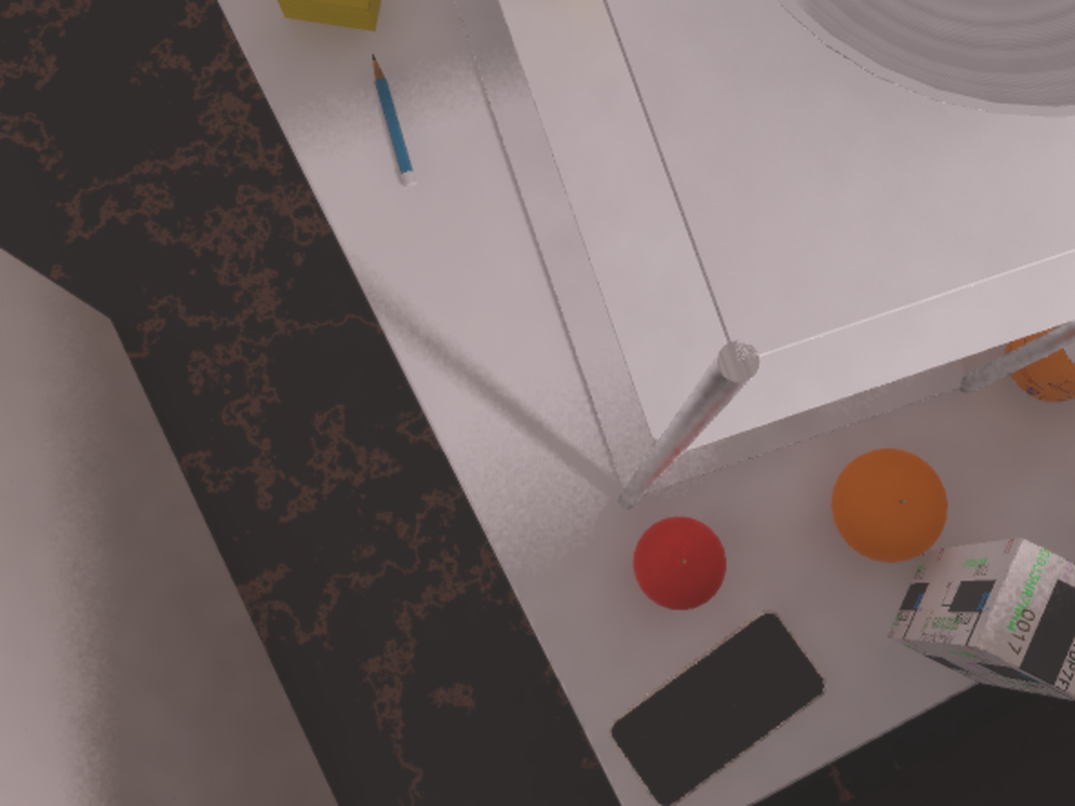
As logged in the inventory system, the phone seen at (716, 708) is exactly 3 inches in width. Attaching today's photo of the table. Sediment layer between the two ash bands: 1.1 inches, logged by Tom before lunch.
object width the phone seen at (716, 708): 3 inches
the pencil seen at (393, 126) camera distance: 48 inches
